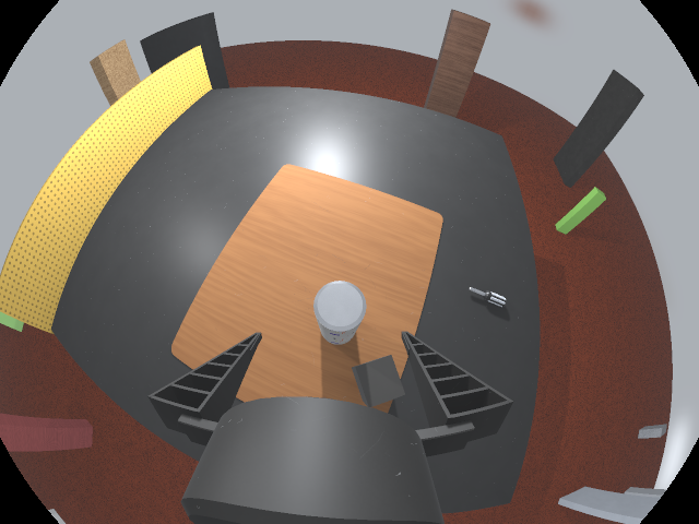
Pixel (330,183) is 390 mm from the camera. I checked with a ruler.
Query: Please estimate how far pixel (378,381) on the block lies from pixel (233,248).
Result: Measured point to point, pixel (378,381) on the block and pixel (233,248) are 266 mm apart.
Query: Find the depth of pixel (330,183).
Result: The camera sees pixel (330,183) at a depth of 390 mm.
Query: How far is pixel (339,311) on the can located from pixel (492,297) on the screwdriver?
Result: Measured point to point, pixel (339,311) on the can and pixel (492,297) on the screwdriver are 242 mm apart.
